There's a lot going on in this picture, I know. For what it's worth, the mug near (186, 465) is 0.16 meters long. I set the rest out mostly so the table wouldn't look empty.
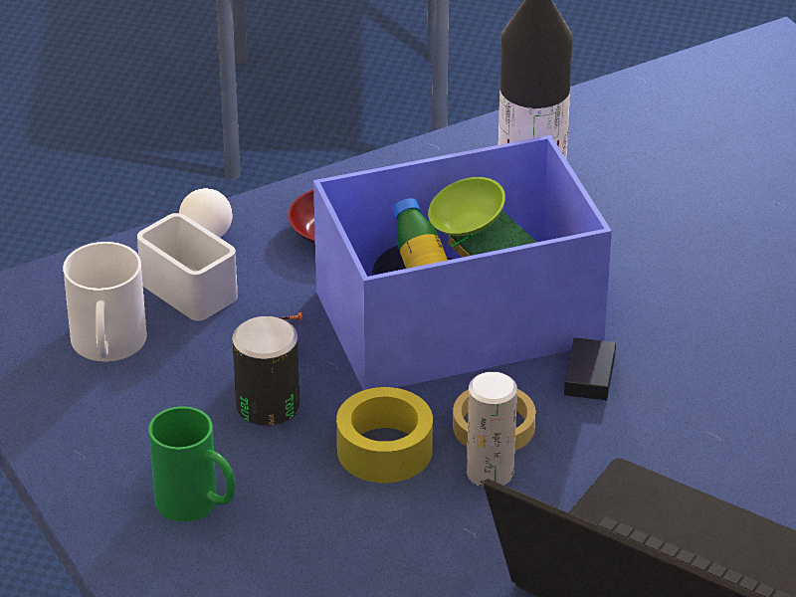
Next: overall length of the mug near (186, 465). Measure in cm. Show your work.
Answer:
Real size ≈ 16.0 cm (as stated)
No estimate is needed, so the answer is 16.0 cm.
